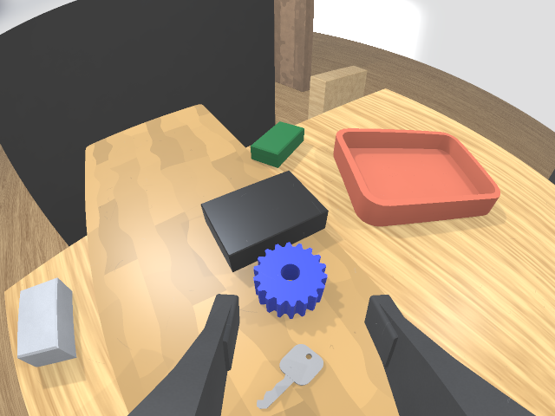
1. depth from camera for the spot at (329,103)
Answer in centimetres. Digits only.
178.7
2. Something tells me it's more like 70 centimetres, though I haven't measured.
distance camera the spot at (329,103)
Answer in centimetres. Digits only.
178.7
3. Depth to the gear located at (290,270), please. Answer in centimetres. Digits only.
19
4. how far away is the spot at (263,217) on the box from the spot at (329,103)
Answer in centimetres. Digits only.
177.7
